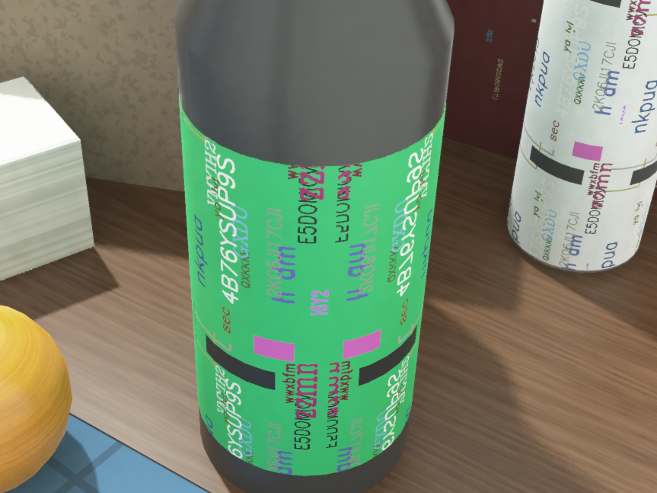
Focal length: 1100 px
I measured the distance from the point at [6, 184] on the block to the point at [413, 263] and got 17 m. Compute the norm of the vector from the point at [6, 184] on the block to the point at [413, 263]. I think there's been a mix-up: it looks like 17 centimeters, not 17 m.
